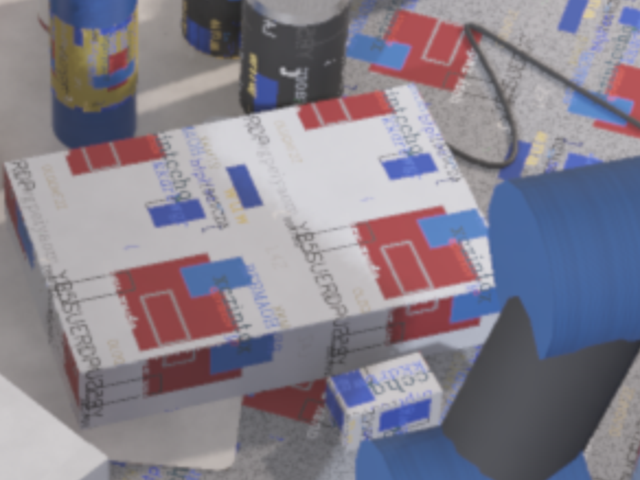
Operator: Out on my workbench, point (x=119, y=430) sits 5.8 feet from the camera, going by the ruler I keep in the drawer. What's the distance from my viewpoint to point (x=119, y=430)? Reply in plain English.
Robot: From what you told me, 5.8 feet.
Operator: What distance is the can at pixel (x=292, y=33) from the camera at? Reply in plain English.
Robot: The depth is 6.2 feet.
